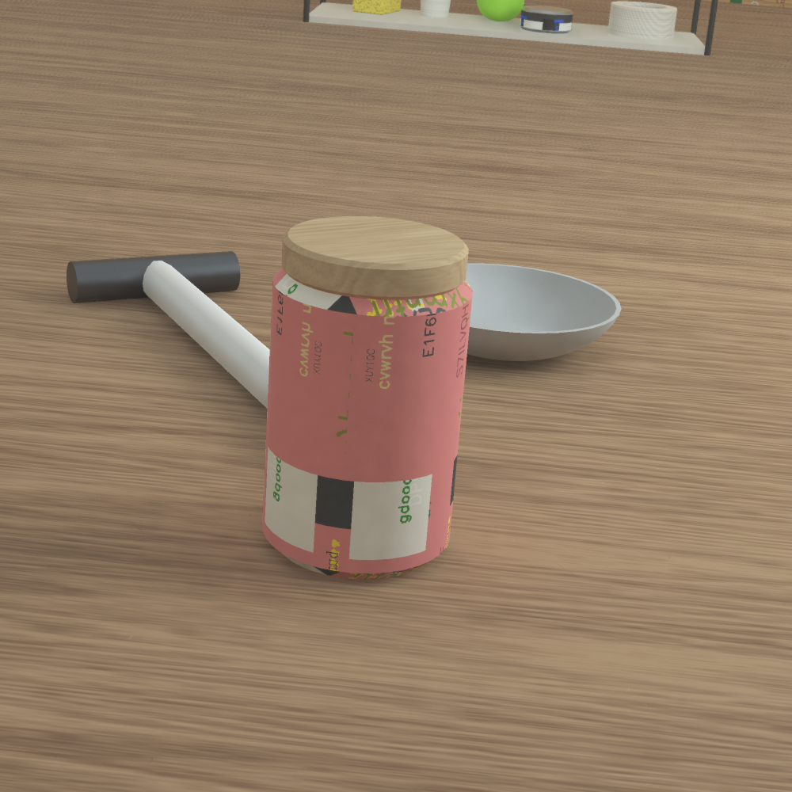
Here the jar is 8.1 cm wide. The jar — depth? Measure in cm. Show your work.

True span ≈ 8.1 cm, as given
Endpoints: (268, 393), (462, 402)
Span in the image = √((462 - 268)² + (402 - 393)²) = 194 px
Focal length ≈ 1460 px
Depth = focal length × true span / span in the image = 1460 × 8.1 / 194 = 61.0 cm
